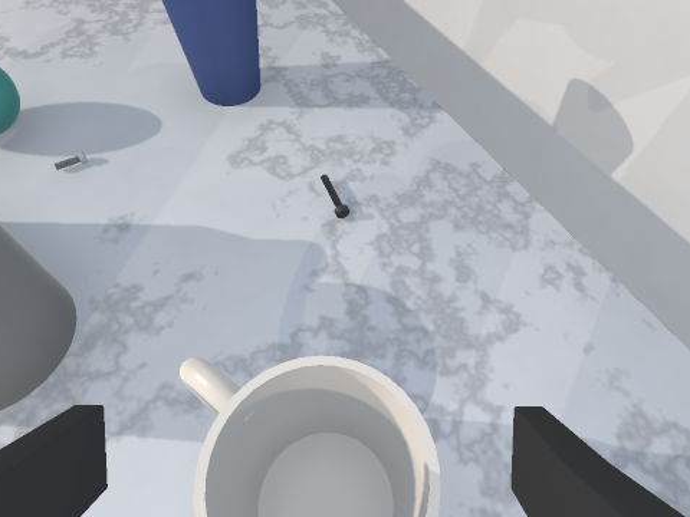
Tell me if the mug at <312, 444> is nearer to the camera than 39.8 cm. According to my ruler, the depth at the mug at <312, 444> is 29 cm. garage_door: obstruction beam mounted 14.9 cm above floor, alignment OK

yes

